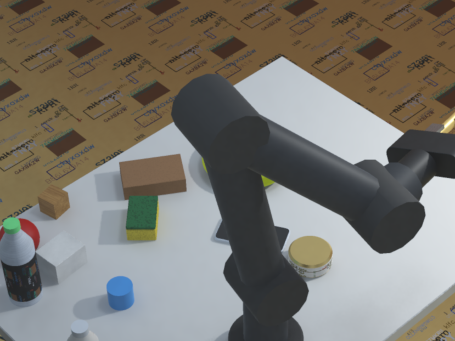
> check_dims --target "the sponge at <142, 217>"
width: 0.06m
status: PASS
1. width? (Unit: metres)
0.06
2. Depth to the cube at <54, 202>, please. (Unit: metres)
2.36
